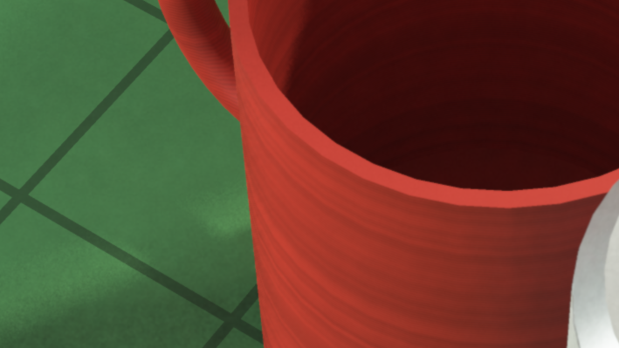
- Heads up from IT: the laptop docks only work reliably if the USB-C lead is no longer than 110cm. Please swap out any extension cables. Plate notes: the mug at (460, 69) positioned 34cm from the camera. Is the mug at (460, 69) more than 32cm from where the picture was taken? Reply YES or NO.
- YES
